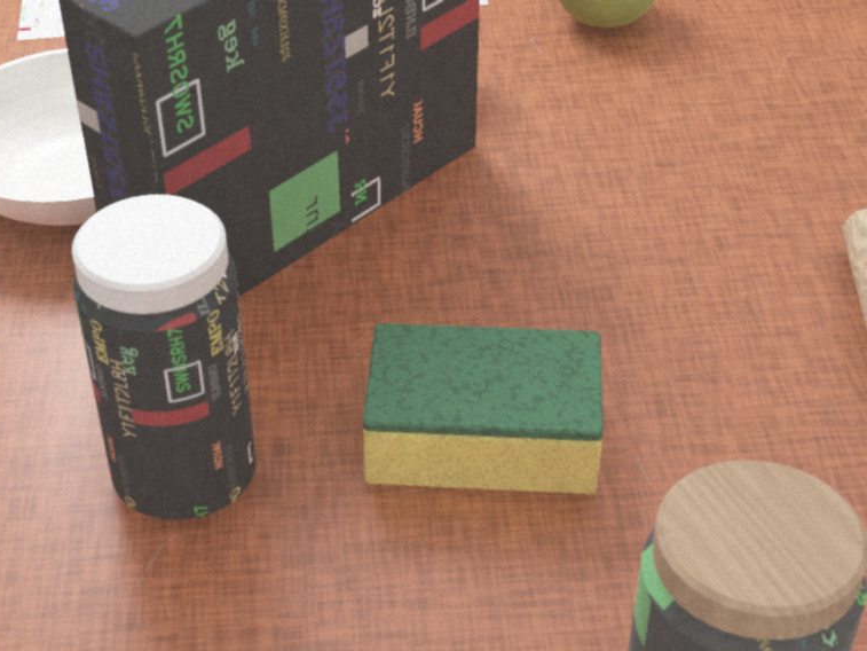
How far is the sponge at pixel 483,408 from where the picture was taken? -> 26.4 inches
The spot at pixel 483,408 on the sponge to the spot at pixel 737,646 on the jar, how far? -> 8.8 inches
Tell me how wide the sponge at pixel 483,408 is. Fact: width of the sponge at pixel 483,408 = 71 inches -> 71 inches can't be right. It looks like about 4 inches.
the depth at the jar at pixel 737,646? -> 18.3 inches
